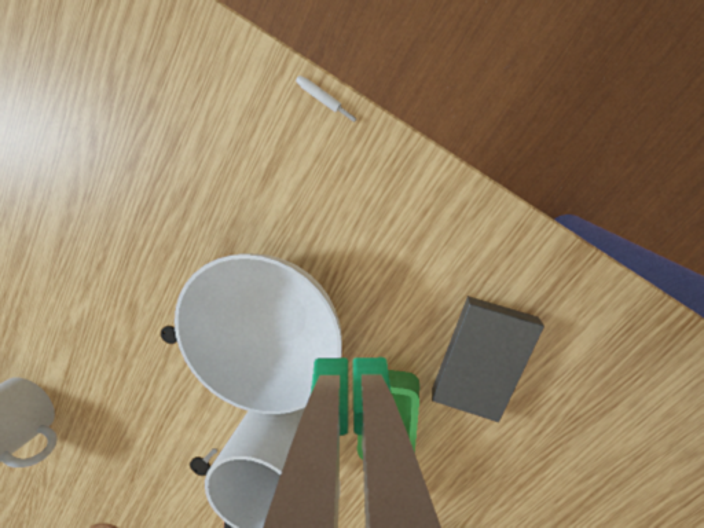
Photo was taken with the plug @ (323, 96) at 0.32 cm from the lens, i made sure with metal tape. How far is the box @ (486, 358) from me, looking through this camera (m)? Roughly 0.352 m
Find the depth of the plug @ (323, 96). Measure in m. Roughly 0.322 m. The 0.32 cm figure must have the wrong number or unit.
